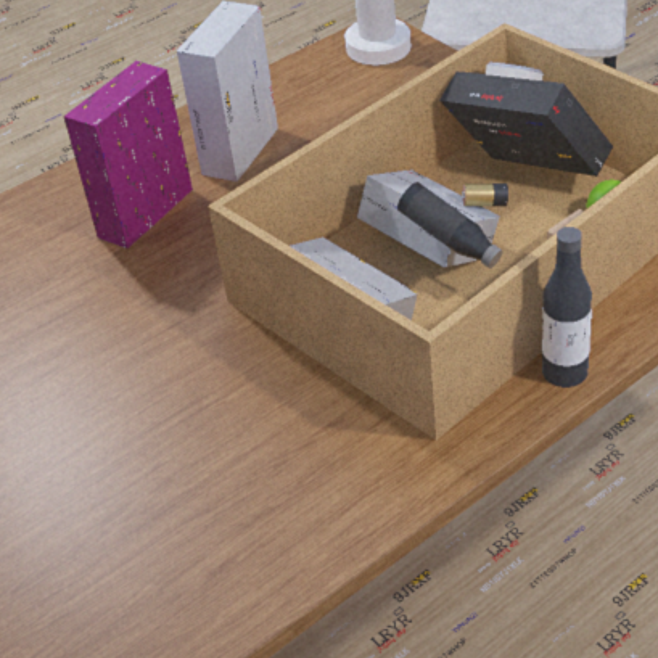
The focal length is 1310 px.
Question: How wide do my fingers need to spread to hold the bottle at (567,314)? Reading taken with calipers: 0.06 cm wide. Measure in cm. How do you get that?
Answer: 0.06 cm can't be right, so I'll go by the picture.
Distance from the camera: about 161.1 cm
Opposite edges: (544, 307), (591, 307)
Size in pixels = 591 - 544 = 47 px
Physical size = distance from the camera * size in pixels / focal length = 161.1 * 47 / 1310 = 5.8 cm
